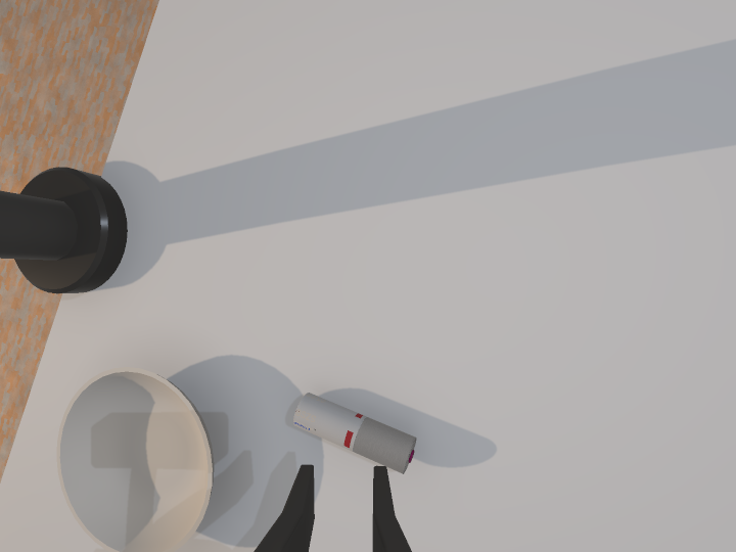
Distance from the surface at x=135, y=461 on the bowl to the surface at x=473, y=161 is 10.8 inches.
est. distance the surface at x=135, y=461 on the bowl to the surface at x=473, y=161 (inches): 10.8
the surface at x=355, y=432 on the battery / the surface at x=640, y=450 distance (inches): 5.3
